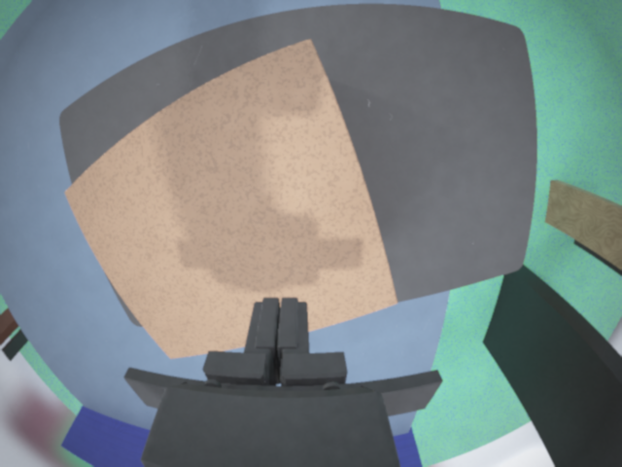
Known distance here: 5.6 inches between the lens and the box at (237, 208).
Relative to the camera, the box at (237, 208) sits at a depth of 5.6 inches.
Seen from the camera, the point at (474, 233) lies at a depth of 9.7 inches.
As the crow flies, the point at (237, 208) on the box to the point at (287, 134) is 2 inches.
